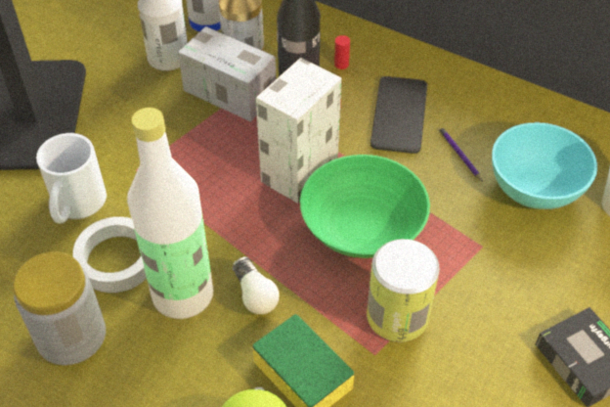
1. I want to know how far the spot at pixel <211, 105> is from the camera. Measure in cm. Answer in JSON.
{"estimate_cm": 127.6}
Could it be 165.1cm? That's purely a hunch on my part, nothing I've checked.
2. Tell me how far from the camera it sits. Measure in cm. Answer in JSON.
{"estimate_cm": 127.6}
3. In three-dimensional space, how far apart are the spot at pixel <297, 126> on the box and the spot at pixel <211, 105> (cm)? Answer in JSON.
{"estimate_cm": 27}
